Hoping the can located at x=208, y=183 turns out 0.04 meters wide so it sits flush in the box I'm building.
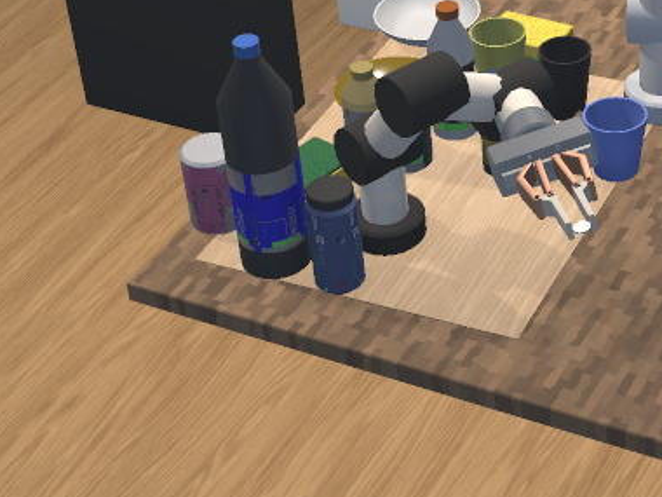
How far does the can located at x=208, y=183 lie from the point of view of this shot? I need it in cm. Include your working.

True size ≈ 5.4 cm
Edge pixels: (186, 188), (227, 181)
Size in pixels = √((227 − 186)² + (188 − 181)²) = 42 px
Focal length ≈ 1880 px
Distance from the camera = focal length × true size ÷ size in pixels = 1880 × 5.4 ÷ 42 = 241.7 cm
